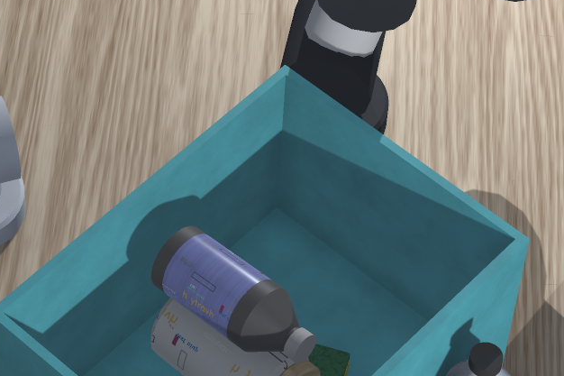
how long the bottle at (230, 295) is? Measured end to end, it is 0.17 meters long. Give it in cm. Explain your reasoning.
Actual size = 17.0 cm (given)
Answer: 17.0 cm
